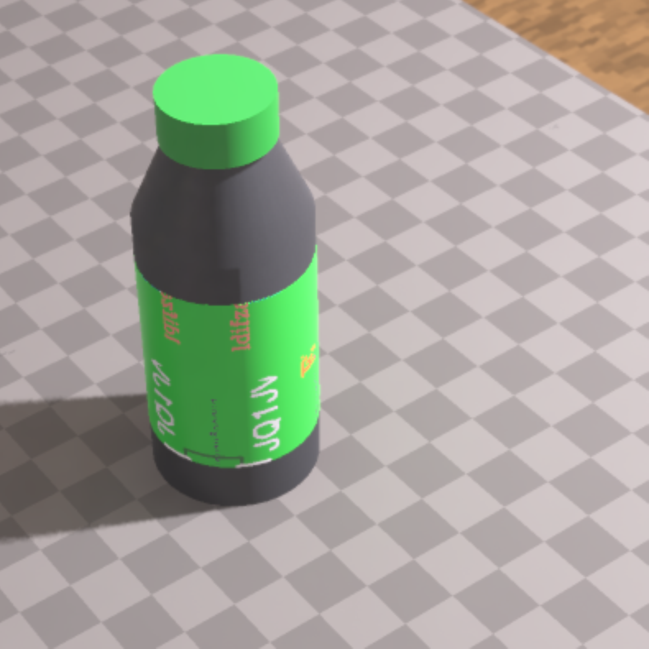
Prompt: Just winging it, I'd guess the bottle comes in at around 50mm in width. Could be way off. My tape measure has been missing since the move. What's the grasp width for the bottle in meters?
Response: 0.045

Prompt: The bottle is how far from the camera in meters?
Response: 0.469

